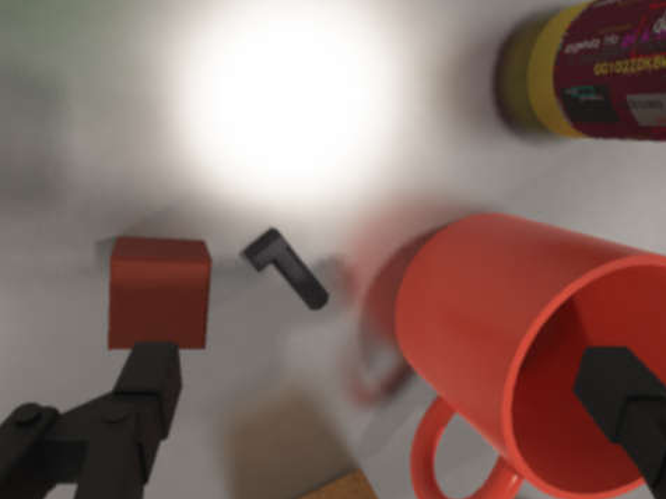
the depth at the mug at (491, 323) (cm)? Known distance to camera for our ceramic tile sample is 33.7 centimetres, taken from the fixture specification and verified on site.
17 centimetres

